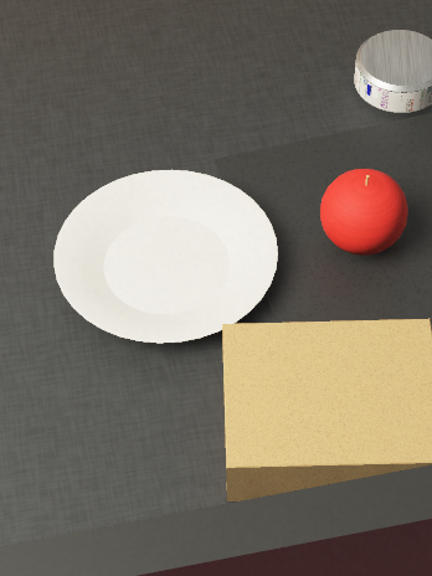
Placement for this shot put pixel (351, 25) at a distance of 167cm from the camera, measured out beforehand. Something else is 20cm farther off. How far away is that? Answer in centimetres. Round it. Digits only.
187

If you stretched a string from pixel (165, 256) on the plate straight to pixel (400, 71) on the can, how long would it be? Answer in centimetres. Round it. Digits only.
36

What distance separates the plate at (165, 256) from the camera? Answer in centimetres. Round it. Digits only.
144

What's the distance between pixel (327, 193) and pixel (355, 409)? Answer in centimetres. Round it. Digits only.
27

